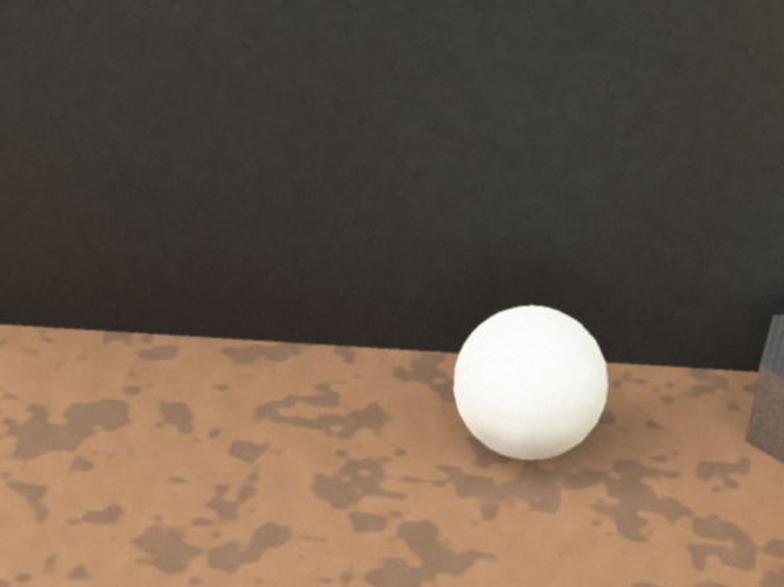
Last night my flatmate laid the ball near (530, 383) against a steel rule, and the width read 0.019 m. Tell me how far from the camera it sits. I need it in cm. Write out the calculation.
Physical span = 1.9 cm (your figure)
Opposite edges: (455, 382), (606, 382)
Apparent span = 606 - 455 = 151 px
Focal length ≈ 1700 px
Distance = focal length * physical span / apparent span = 1700 * 1.9 / 151 = 21.4 cm
